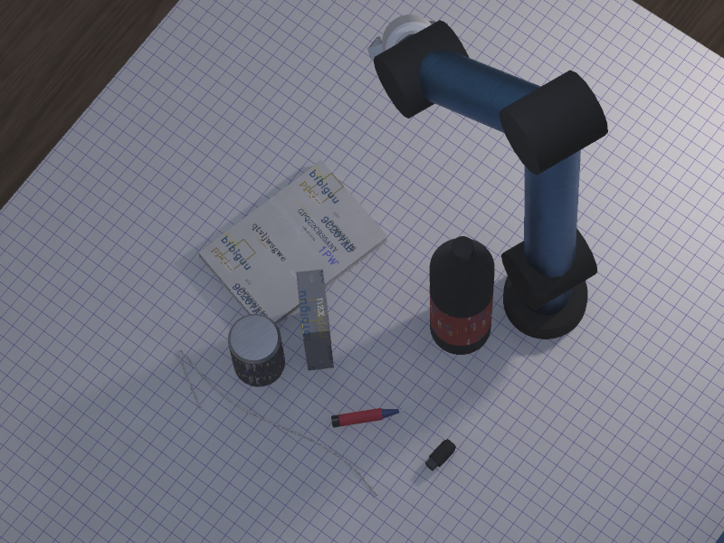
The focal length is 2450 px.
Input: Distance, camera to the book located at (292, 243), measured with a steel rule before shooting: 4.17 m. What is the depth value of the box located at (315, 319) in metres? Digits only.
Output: 3.94
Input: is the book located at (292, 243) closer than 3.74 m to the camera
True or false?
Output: false
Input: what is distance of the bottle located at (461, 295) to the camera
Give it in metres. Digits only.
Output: 3.85
